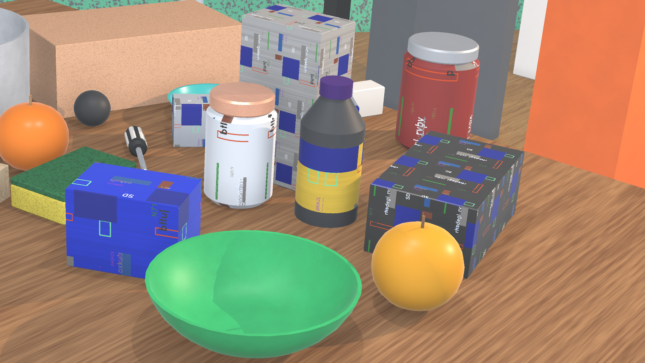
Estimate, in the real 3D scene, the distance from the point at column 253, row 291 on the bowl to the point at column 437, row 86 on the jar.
about 381 mm
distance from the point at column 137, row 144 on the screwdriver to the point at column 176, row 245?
about 285 mm
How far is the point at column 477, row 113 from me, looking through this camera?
about 3144 mm
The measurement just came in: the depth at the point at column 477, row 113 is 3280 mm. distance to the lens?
3280 mm
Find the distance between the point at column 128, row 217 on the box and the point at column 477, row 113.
about 2490 mm
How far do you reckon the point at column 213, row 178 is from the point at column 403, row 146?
about 282 mm
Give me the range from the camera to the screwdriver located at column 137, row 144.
about 1139 mm
